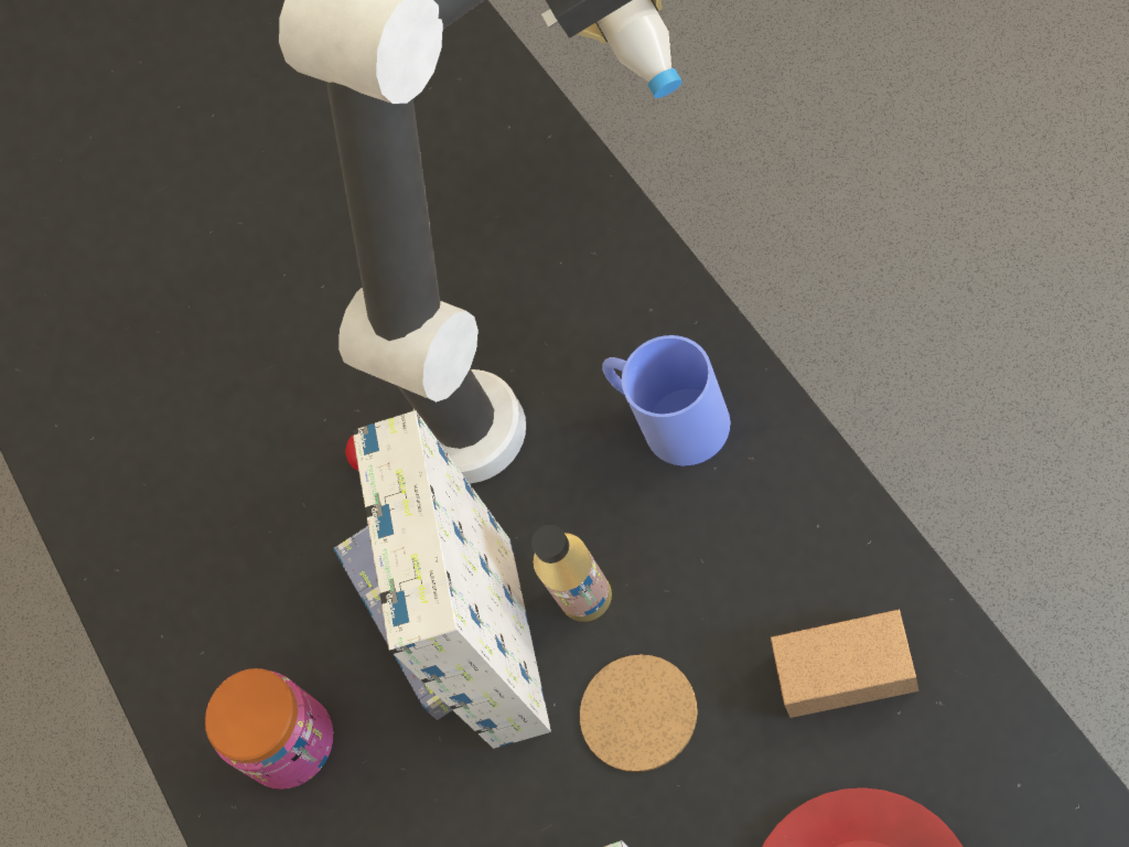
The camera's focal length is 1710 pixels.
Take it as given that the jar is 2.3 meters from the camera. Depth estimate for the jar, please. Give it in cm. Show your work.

Depth ≈ 230.0 cm, as given
So the depth is 230.0 cm.
